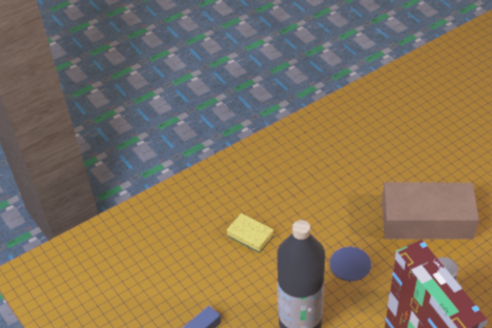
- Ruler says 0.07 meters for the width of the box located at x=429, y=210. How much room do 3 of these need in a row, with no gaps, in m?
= 0.21
